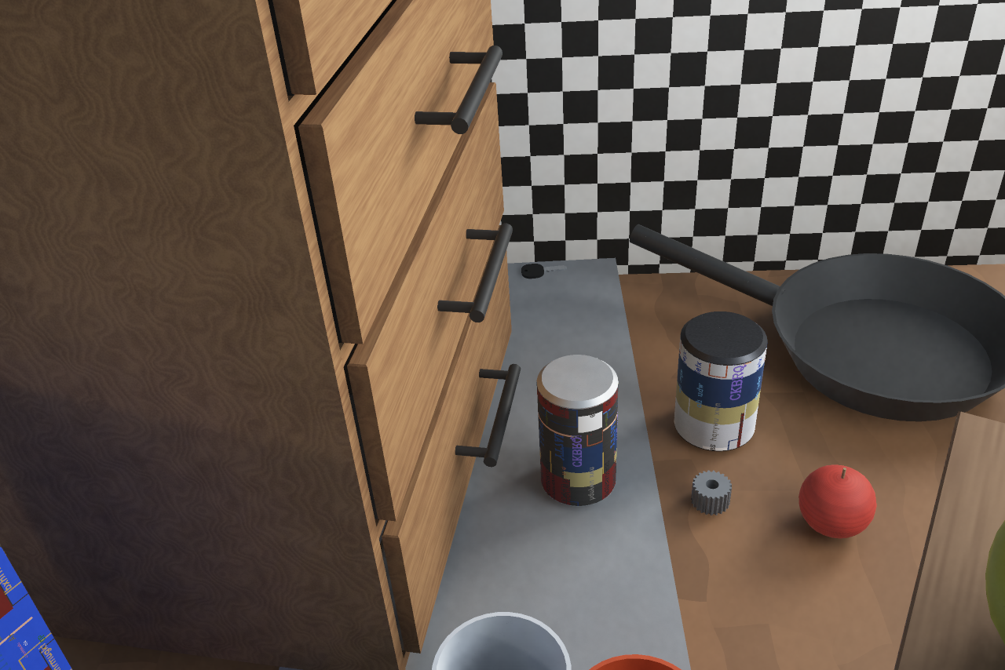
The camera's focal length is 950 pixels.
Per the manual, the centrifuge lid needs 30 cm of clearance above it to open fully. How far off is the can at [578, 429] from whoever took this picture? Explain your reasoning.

True size: about 6.4 cm
Endpoints: (539, 430), (616, 430)
Apparent size = 616 - 539 = 77 px
Distance = focal length * true size / apparent size = 950 * 6.4 / 77 = 79.0 cm
